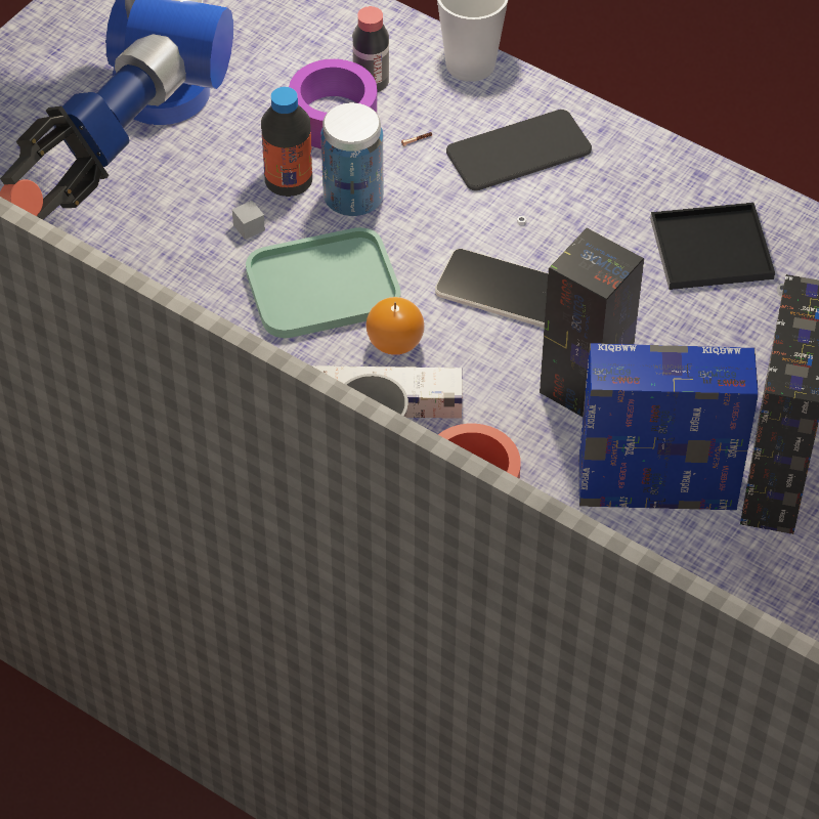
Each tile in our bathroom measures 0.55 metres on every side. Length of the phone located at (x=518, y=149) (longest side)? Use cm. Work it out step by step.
Distance from the camera ≈ 282.7 cm
Endpoints: (457, 169), (580, 130)
Size in pixels = √((580 − 457)² + (169 − 130)²) = 129 px
Focal length ≈ 2400 px
Physical size = distance from the camera × size in pixels / focal length = 282.7 × 129 / 2400 = 15.2 cm
